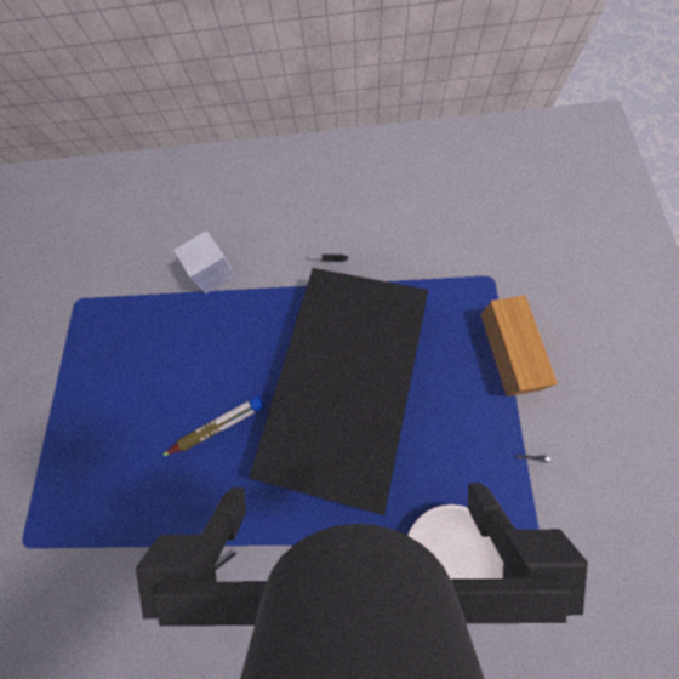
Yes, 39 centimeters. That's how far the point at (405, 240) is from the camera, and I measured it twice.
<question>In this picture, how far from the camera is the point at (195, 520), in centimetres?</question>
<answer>Around 31.7 cm.</answer>
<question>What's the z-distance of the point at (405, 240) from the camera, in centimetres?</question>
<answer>39 cm.</answer>
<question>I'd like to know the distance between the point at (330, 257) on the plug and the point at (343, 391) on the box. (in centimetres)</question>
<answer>Around 14.6 cm.</answer>
